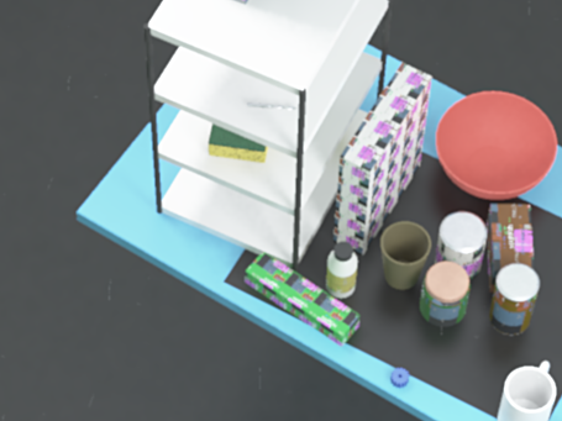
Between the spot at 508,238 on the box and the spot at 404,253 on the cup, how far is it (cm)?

17 cm.

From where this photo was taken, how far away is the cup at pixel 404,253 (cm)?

340 cm.

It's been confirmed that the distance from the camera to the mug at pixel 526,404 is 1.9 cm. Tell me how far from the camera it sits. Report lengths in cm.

About 329 cm, going by the photo. Is 1.9 cm a typo?

